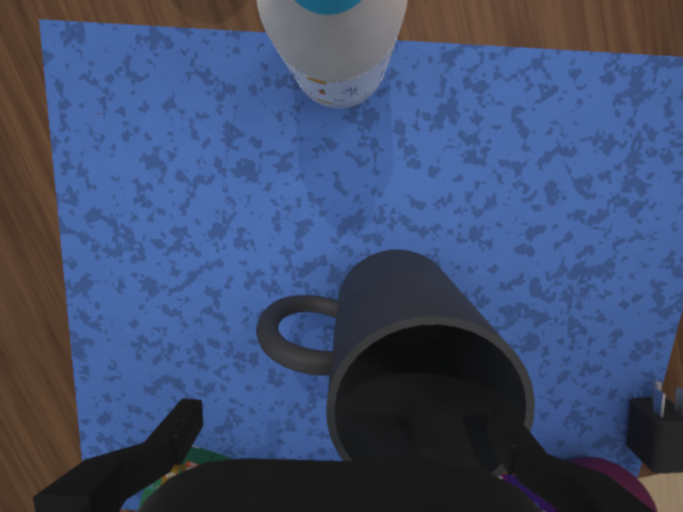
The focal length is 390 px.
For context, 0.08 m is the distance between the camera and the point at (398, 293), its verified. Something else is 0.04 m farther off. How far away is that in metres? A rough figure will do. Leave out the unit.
0.12
